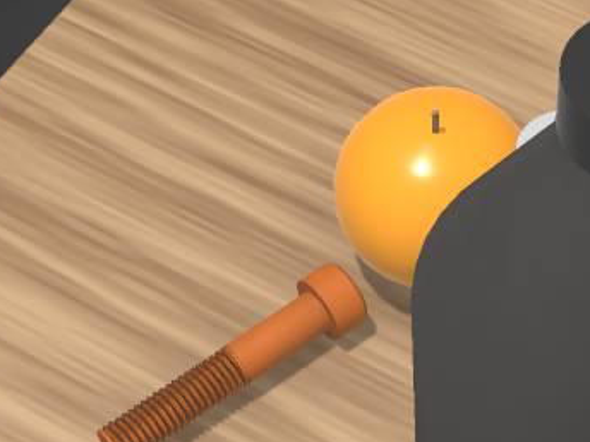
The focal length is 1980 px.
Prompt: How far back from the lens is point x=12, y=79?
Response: Around 78 cm

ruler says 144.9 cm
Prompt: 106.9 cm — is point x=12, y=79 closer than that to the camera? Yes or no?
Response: No

